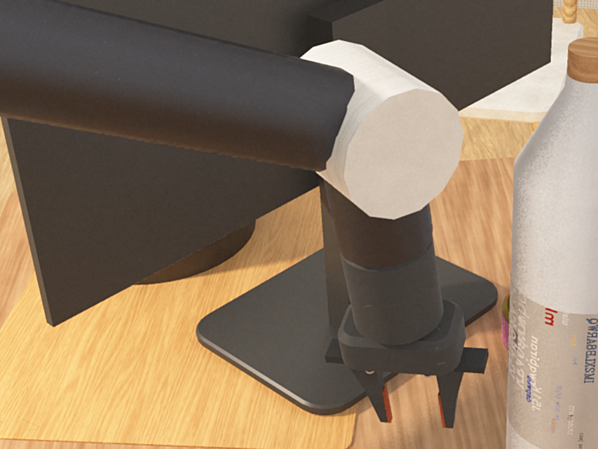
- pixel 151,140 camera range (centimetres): 52.3
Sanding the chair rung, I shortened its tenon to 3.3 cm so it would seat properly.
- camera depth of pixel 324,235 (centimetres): 91.8
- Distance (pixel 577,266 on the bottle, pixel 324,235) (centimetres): 26.6
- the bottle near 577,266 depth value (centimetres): 69.6
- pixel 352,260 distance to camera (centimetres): 61.8
